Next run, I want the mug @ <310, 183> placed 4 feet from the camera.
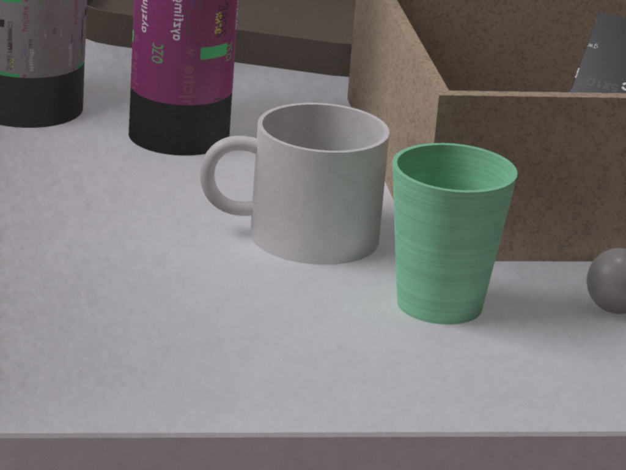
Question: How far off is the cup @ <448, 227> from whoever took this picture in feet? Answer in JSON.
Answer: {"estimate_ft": 4}

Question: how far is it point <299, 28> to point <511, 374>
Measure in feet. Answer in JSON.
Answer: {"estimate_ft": 2}

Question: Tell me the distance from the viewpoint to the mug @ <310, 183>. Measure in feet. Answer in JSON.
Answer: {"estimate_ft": 5}

